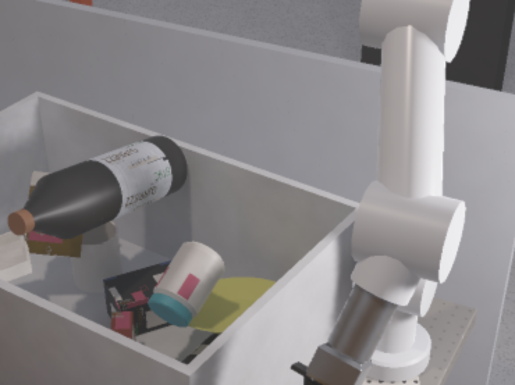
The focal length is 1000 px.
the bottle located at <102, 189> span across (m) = 0.08
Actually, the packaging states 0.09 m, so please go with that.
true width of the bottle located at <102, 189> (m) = 0.09
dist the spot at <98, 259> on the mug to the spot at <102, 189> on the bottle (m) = 0.23
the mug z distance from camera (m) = 1.62
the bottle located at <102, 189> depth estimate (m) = 1.41
